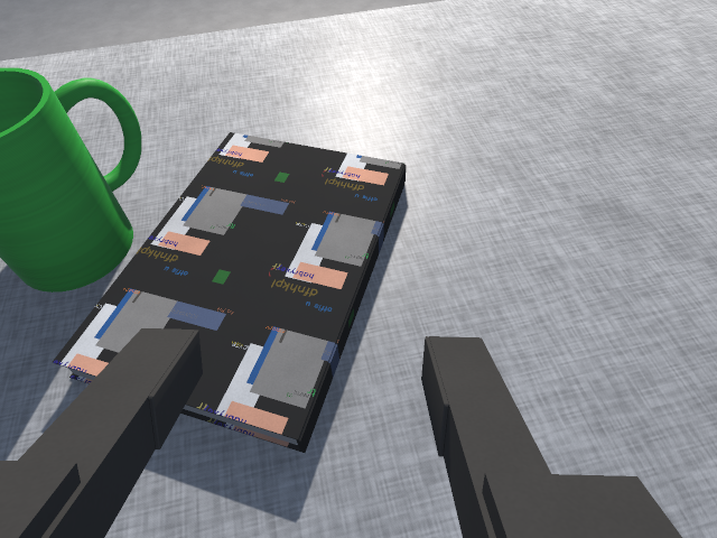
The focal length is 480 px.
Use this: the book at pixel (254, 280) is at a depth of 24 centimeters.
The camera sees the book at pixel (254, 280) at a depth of 24 centimeters.
